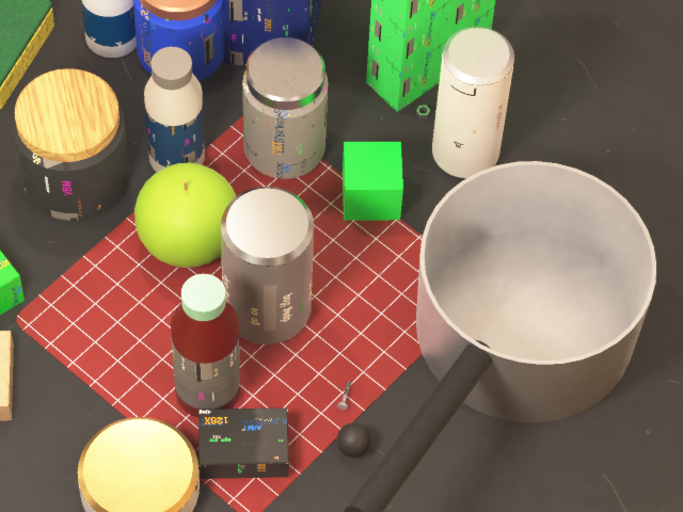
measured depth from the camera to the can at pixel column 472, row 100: 1.7 meters
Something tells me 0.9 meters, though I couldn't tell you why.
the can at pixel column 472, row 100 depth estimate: 1.7 meters
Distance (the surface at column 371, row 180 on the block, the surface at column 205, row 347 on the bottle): 0.2 meters
